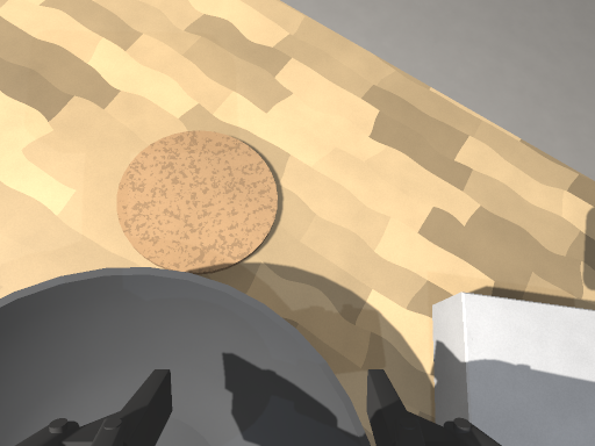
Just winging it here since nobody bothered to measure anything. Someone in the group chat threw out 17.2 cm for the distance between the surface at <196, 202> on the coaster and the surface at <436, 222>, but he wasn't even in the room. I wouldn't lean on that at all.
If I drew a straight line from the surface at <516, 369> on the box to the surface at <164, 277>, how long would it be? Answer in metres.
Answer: 0.155 m.
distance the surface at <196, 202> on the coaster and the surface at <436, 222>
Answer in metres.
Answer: 0.137 m.
